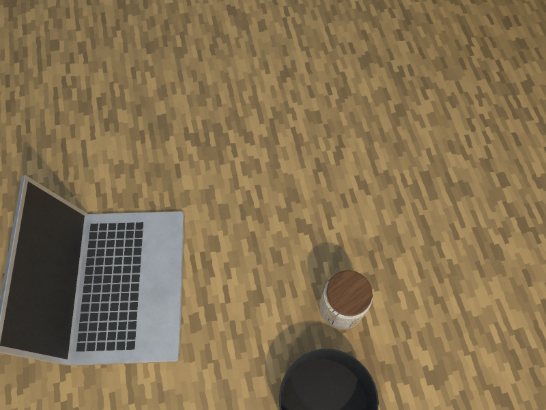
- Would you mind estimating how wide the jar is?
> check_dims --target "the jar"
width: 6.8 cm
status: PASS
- 6.8 cm
